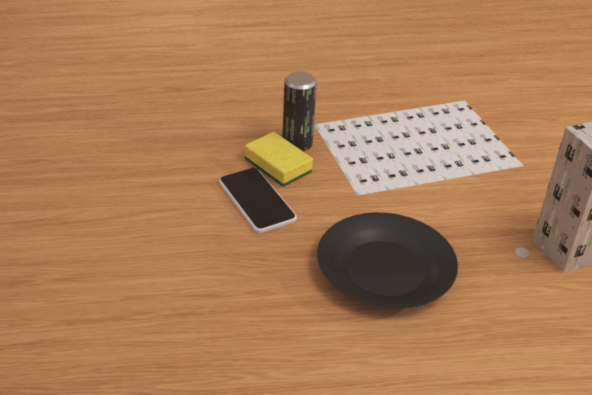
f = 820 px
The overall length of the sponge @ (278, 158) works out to 0.11m.
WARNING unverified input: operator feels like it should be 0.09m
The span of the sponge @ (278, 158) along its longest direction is 0.11m.
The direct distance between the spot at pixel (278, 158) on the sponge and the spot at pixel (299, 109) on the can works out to 0.09m.
